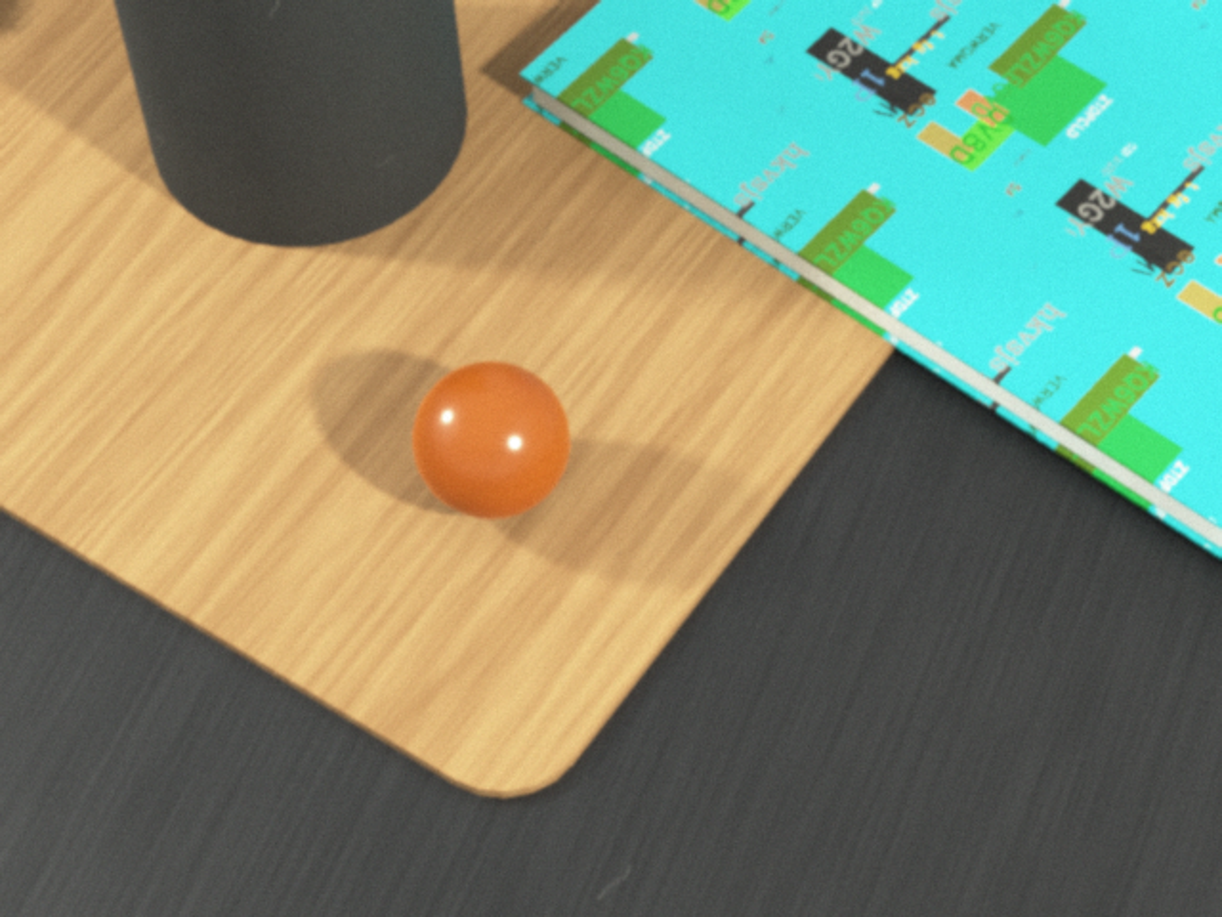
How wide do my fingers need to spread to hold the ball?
3 cm.
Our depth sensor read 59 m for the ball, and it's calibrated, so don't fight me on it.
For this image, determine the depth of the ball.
About 58.9 cm, going by the photo. Is 59 m a typo?
